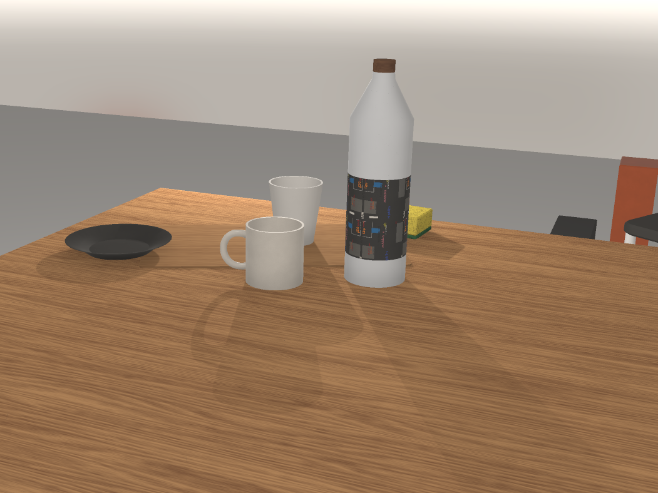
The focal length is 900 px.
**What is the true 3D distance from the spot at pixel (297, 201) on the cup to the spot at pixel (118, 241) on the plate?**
Roughly 0.292 metres.

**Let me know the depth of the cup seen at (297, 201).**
Roughly 1.396 metres.

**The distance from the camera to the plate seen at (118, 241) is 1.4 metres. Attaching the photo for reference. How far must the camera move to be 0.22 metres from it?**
1.18 metres.

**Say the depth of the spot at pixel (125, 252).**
Roughly 1.347 metres.

